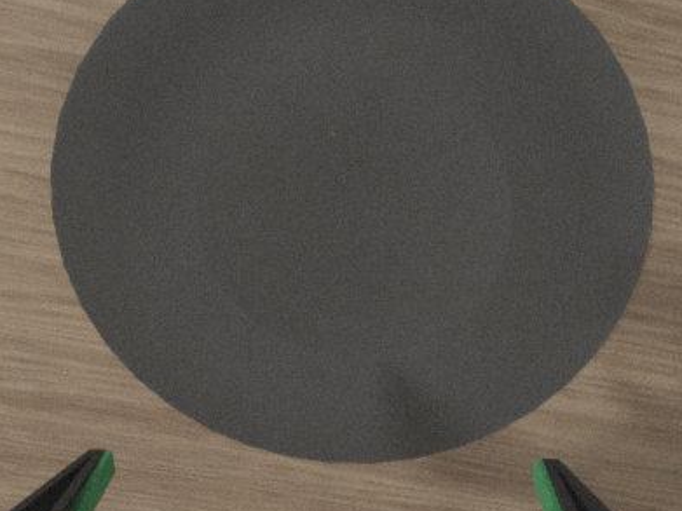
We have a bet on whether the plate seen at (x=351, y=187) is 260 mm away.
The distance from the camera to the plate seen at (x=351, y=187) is 210 mm.
